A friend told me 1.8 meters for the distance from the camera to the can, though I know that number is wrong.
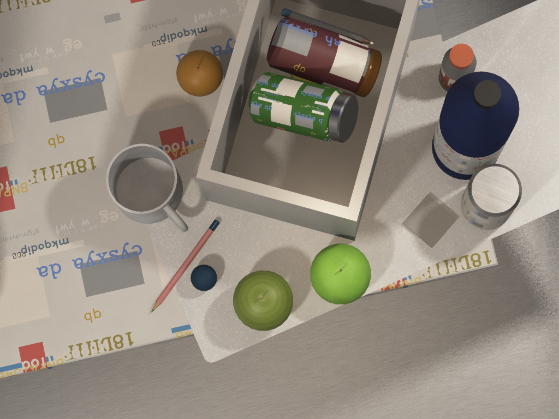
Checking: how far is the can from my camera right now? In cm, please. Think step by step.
True span ≈ 6.4 cm
Opposite edges: (467, 185), (514, 208)
Span in pixels = √((514 - 467)² + (208 - 185)²) = 52 px
Focal length ≈ 1680 px
Depth = focal length × true span / span in pixels = 1680 × 6.4 / 52 = 206.8 cm
